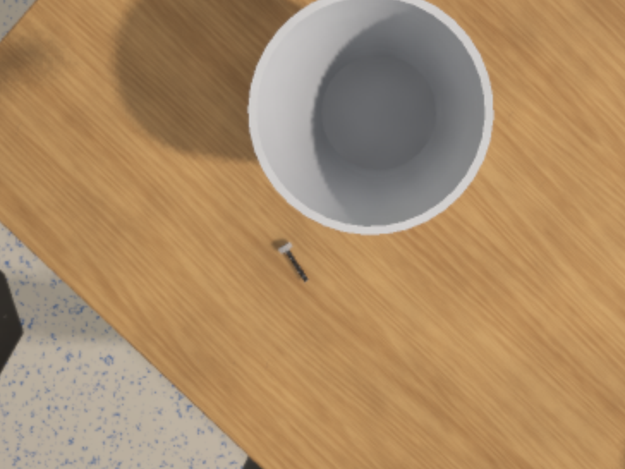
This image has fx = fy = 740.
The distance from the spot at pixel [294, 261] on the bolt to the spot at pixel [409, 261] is 6 centimeters.
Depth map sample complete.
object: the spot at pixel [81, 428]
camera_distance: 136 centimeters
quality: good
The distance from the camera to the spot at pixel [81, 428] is 136 centimeters.
